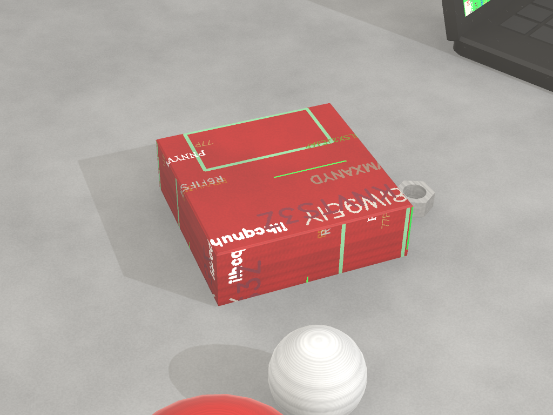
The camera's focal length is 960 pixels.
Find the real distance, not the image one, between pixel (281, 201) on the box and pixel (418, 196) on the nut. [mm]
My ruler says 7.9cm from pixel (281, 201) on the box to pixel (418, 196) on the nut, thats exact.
Going straight from pixel (281, 201) on the box to pixel (418, 196) on the nut covers 79 millimeters.
